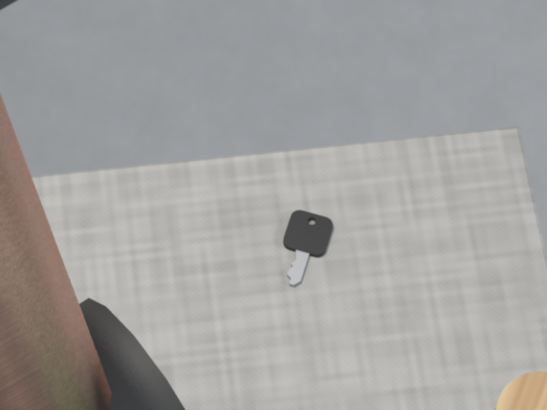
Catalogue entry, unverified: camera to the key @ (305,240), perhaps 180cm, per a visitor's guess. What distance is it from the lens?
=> The depth at the key @ (305,240) is 97.2cm.
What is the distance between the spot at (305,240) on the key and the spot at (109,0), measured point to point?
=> The spot at (305,240) on the key and the spot at (109,0) are 111.2cm apart.
